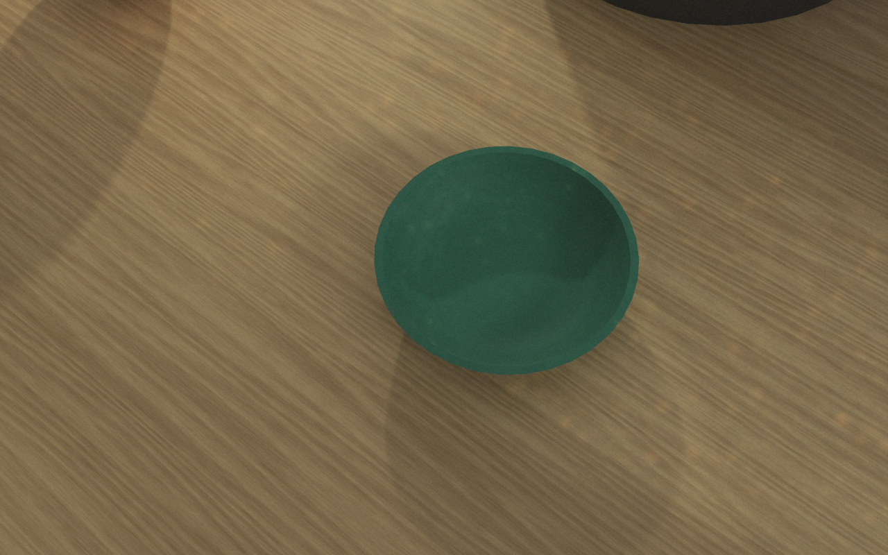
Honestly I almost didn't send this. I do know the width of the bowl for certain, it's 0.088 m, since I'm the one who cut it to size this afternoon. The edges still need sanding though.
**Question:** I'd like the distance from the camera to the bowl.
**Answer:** 0.3 m

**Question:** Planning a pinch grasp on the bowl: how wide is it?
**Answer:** 0.088 m

